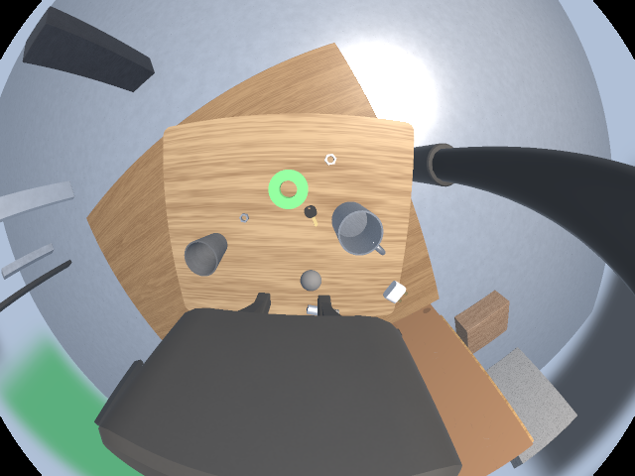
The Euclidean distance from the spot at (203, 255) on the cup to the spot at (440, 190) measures 50 inches.
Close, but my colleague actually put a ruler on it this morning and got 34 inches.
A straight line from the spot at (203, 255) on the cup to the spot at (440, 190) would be 34 inches long.
